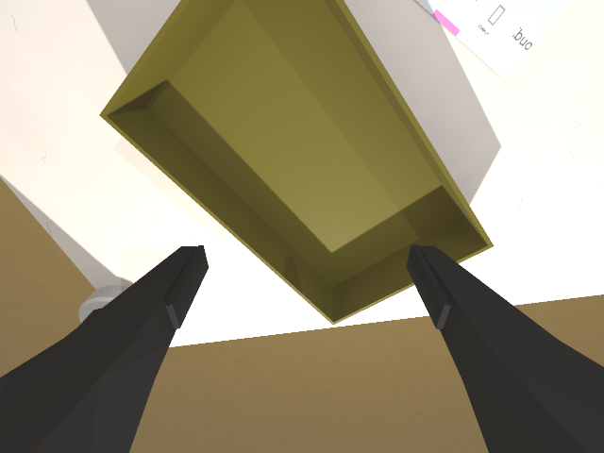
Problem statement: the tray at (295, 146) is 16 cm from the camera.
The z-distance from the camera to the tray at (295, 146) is 16 cm.
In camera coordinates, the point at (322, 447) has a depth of 180 cm.
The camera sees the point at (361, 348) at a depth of 126 cm.
